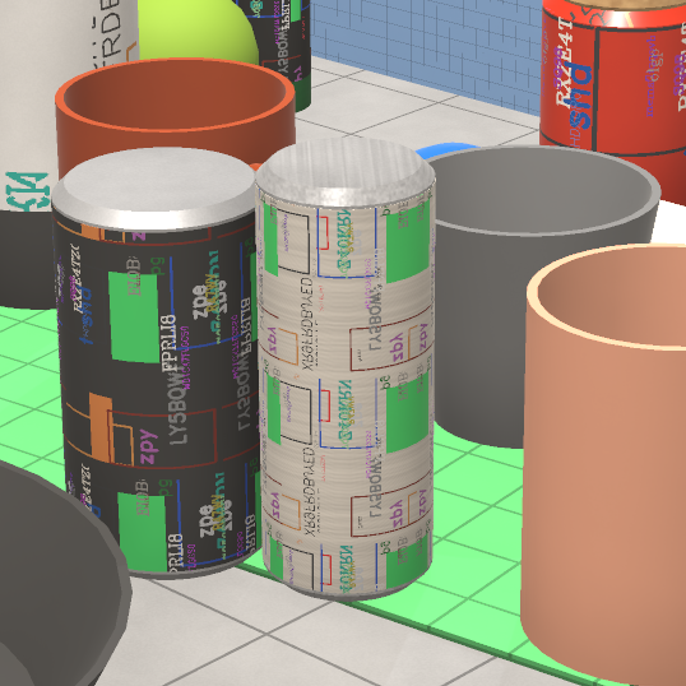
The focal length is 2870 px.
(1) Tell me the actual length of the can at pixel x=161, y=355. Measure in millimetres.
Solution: Probably 134mm.
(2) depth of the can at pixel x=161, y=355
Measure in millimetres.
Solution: About 857mm.
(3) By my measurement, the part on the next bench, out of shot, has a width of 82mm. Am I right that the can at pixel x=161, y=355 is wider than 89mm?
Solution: no
